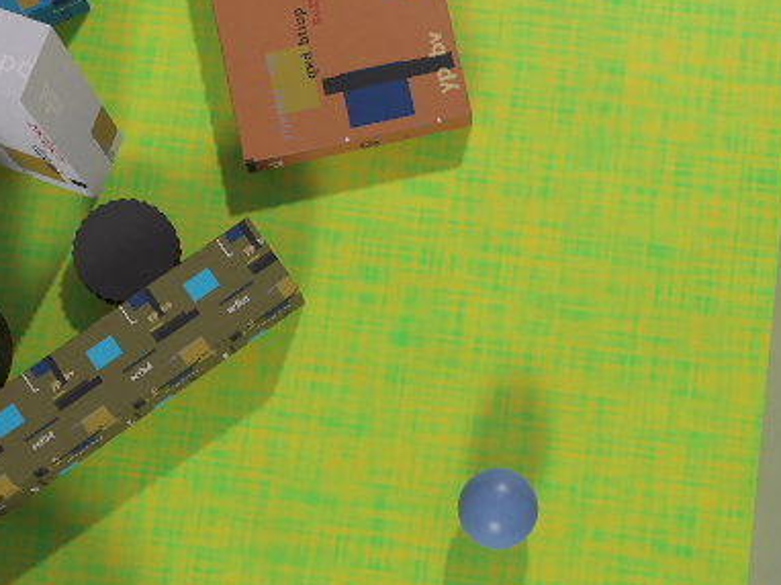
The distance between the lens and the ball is 87.9cm.
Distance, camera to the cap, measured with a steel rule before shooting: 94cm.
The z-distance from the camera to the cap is 94cm.
